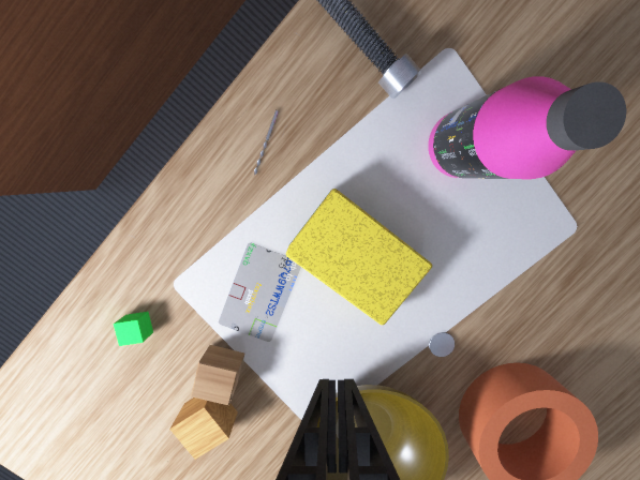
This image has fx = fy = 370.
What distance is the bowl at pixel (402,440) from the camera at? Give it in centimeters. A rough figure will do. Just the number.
37

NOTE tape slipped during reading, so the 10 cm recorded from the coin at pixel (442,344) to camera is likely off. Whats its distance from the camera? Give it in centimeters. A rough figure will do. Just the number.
36

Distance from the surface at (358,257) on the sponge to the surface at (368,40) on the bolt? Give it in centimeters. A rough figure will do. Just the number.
17

